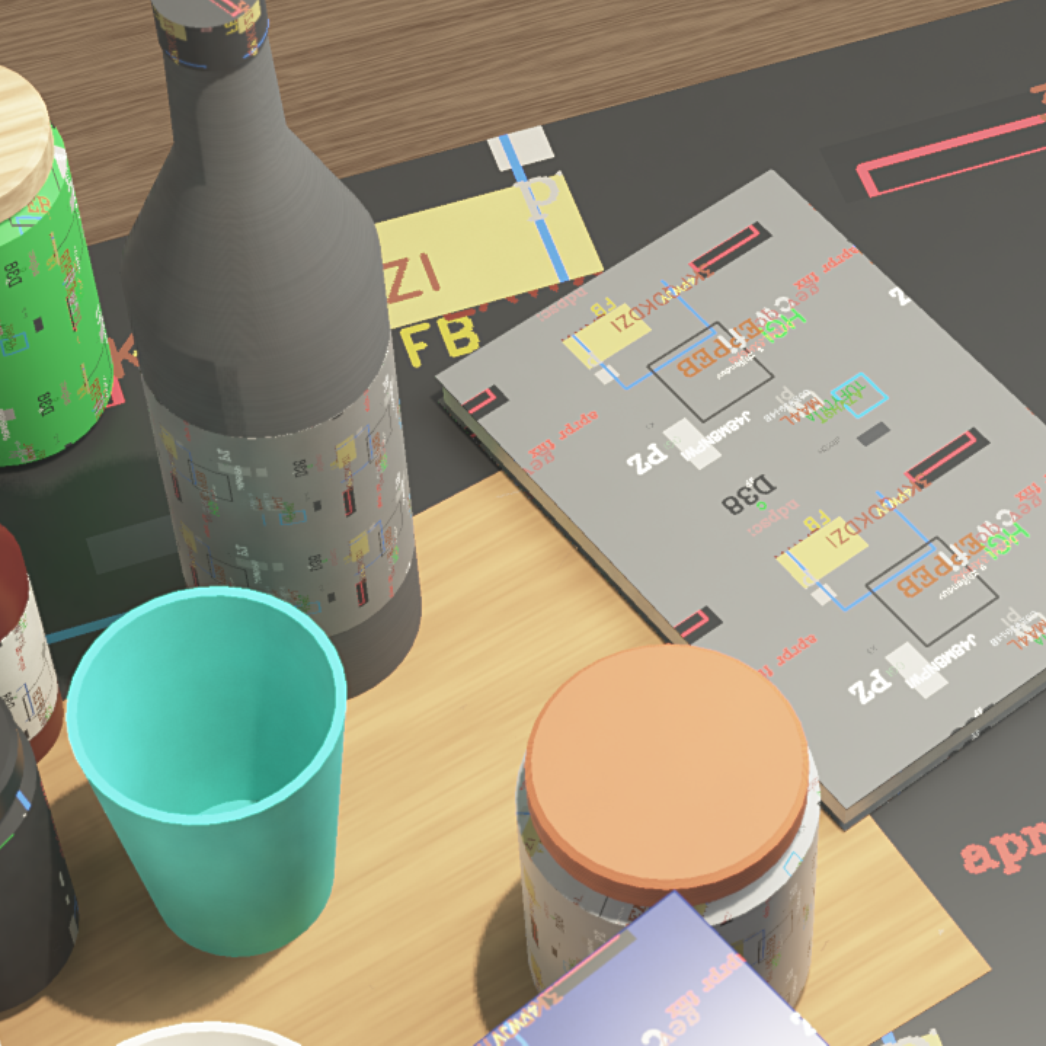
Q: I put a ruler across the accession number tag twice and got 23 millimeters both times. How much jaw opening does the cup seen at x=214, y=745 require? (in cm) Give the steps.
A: Depth ≈ 103.9 cm
Endpoints: (114, 829), (345, 703)
Apparent size = √((345 - 114)² + (829 - 703)²) = 263 px
Focal length ≈ 3520 px
Actual size = depth · apparent size / focal length = 103.9 · 263 / 3520 = 7.8 cm
